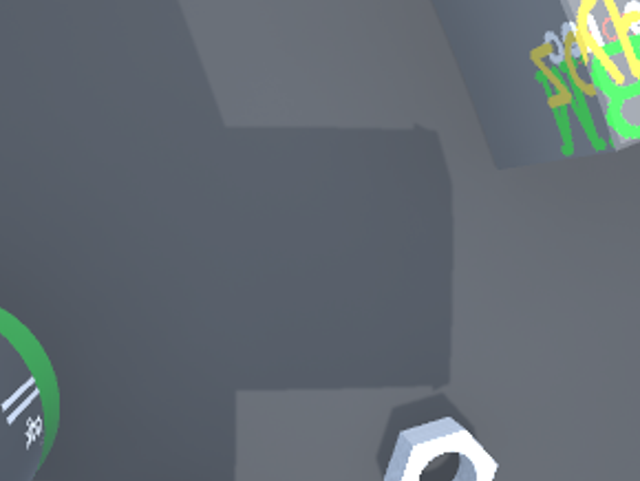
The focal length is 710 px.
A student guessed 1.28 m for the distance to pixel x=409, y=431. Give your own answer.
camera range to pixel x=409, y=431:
0.14 m.
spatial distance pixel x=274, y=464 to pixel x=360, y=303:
0.04 m.
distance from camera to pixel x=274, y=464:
0.14 m.
